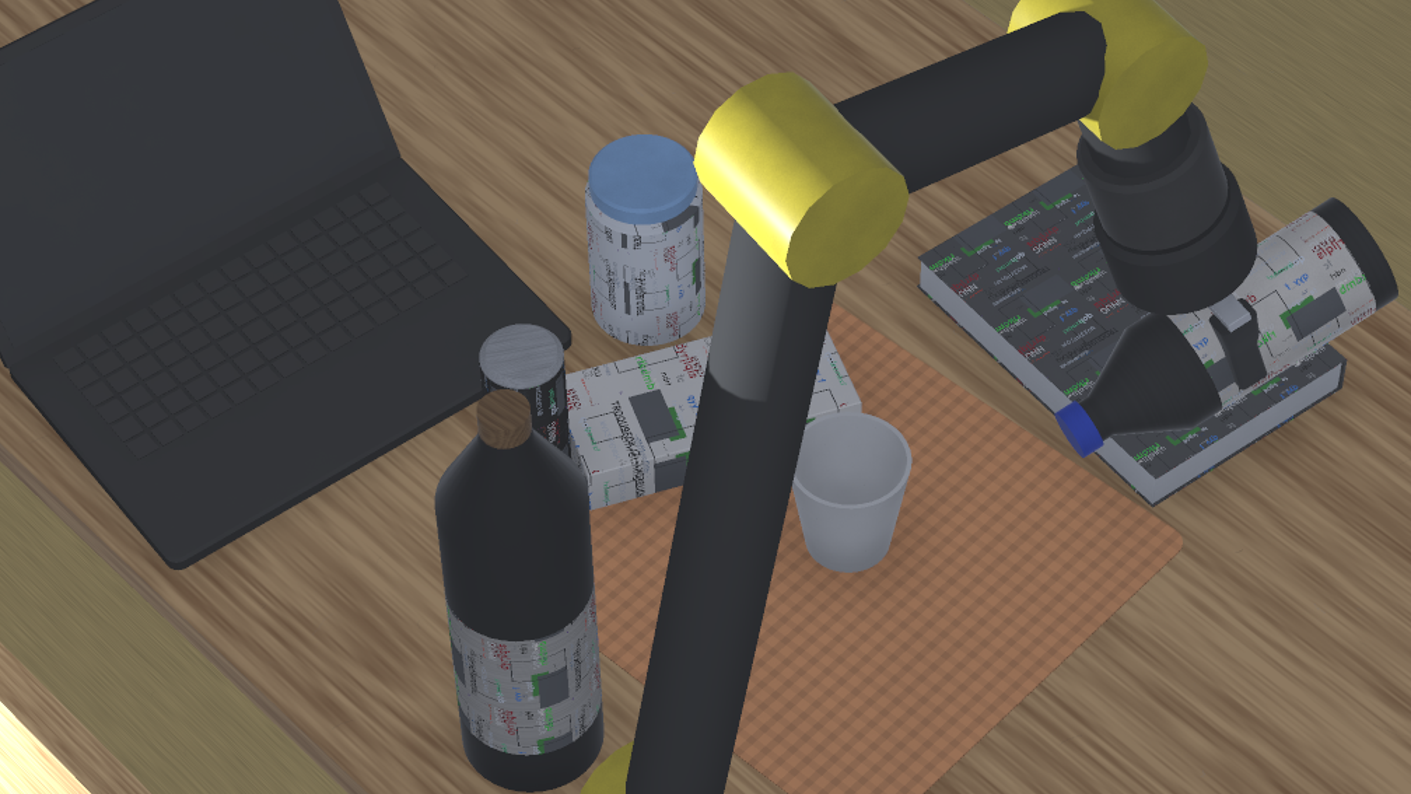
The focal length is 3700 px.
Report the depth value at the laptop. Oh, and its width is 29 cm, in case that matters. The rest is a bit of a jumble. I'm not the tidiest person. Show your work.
Real size = 29.0 cm (your figure)
Opposite edges: (0, 357), (391, 132)
Size in the image = sqrt((391 - 0)^2 + (357 - 132)^2) = 451 px
Distance = focal length * real size / size in the image = 3700 * 29.0 / 451 = 237.9 cm
